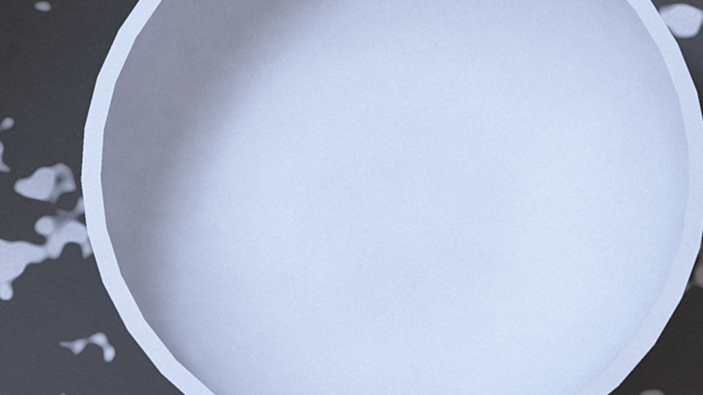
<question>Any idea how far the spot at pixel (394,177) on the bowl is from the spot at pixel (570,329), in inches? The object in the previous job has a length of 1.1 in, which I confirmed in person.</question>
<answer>1.6 in</answer>
